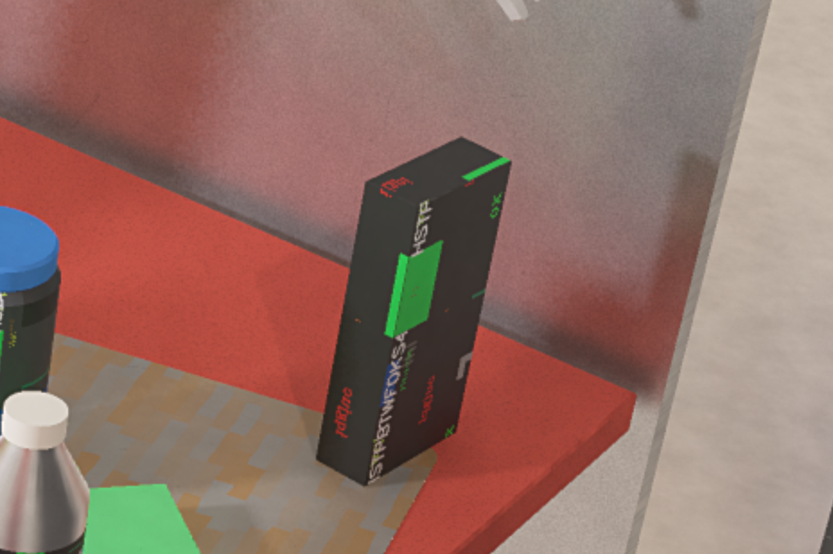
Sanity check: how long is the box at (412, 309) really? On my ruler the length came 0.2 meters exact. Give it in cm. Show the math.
True span = 20.0 cm (your figure)
There's nothing to calculate: the length is 20.0 cm.
